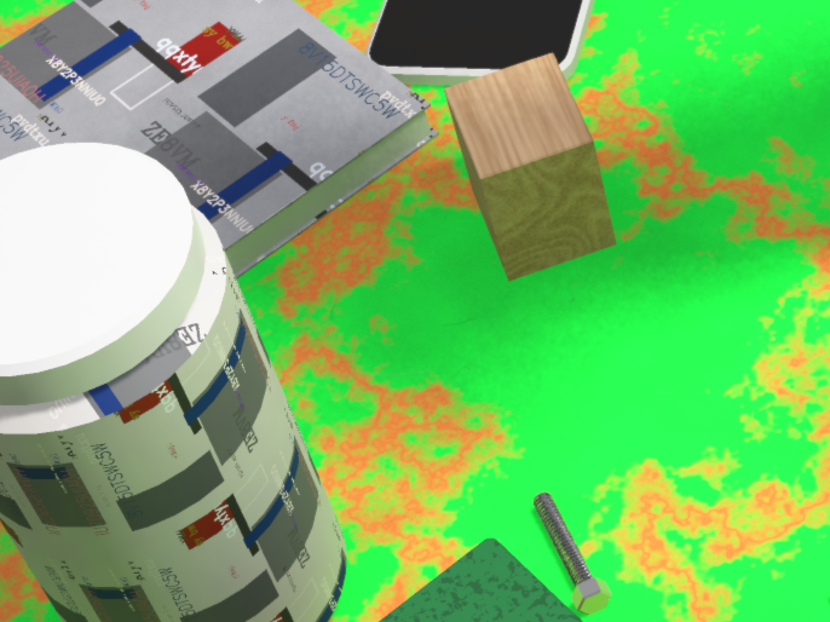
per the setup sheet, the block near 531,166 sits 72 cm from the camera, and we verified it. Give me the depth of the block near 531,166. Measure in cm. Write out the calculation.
Depth = 72.0 cm, as given
Answer: 72.0 cm
